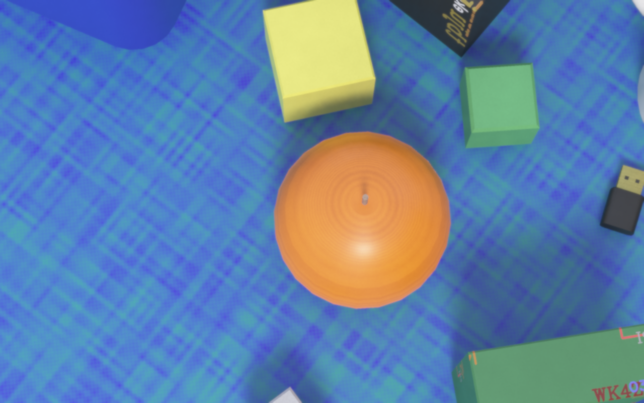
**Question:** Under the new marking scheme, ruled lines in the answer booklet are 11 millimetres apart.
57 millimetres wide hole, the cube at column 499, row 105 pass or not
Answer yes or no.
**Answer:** Yes

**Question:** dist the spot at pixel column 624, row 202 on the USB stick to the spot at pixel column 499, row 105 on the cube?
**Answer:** Around 76 millimetres

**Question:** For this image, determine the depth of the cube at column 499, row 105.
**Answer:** Around 701 millimetres

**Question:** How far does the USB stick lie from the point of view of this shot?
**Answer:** Around 715 millimetres

